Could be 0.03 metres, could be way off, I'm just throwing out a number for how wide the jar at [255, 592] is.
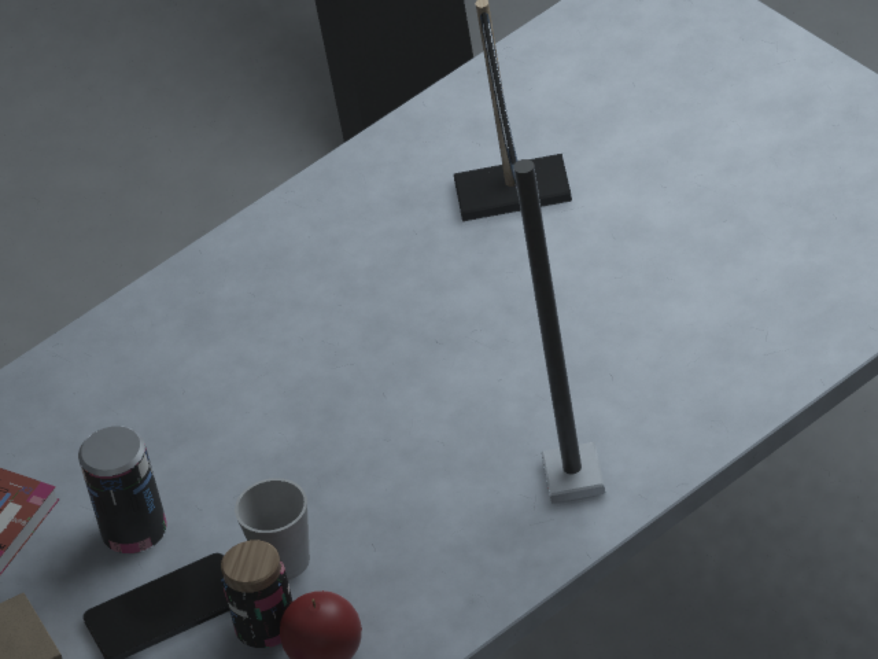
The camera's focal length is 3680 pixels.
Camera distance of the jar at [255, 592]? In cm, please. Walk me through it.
Physical span ≈ 5.8 cm
Opposite edges: (228, 602), (288, 586)
Span in pixels = √((288 - 228)² + (602 - 586)²) = 62 px
Depth = focal length × physical span / span in pixels = 3680 × 5.8 / 62 = 344.3 cm
